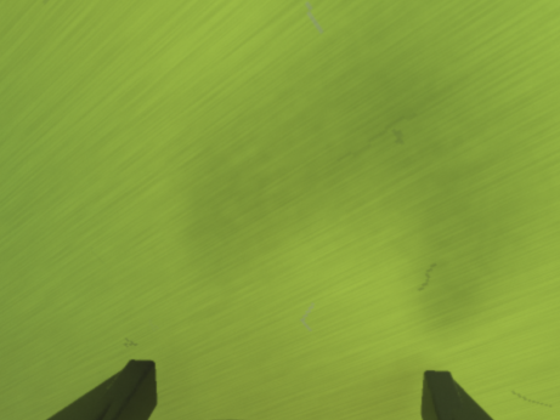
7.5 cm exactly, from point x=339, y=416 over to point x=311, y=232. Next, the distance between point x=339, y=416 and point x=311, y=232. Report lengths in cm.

7.5 cm

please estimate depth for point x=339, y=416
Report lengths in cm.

approx. 18.4 cm

